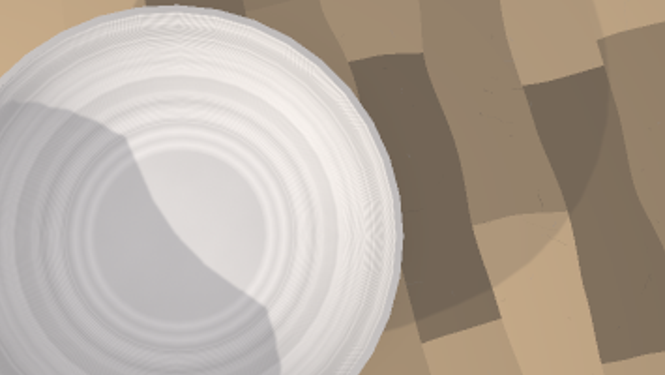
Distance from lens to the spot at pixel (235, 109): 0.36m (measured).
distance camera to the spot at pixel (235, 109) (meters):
0.36
